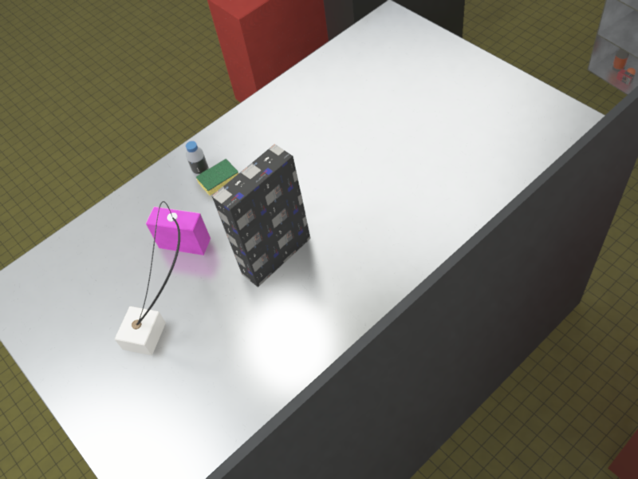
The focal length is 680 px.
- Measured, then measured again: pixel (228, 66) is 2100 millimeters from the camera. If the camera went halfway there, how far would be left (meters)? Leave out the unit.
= 1.05
